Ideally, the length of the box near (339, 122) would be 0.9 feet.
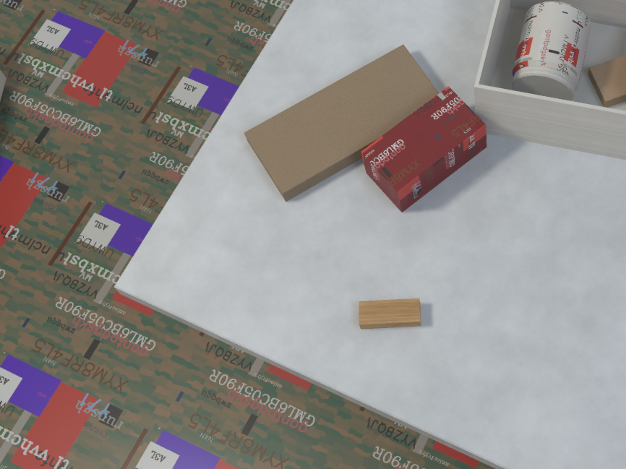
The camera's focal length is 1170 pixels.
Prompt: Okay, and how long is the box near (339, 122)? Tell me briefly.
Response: I make the box near (339, 122) about 0.8 feet.

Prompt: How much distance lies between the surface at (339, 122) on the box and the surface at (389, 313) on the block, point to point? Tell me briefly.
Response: Looks like 0.9 feet.

